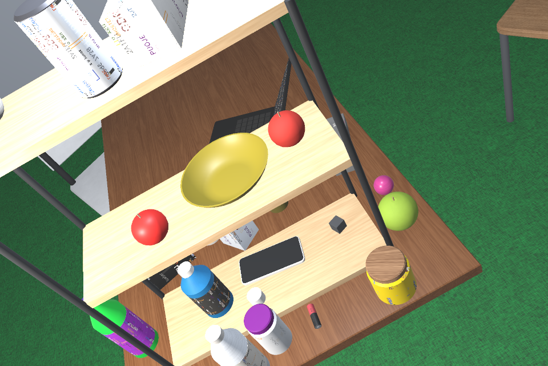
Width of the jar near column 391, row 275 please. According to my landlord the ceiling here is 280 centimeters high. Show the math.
Depth ≈ 86.1 cm
Edge pixels: (372, 284), (410, 265)
Size in the image = sqrt((410 - 372)^2 + (284 - 265)^2) = 42 px
Focal length ≈ 480 px
Real size = depth * size in the image / focal length = 86.1 * 42 / 480 = 7.5 cm
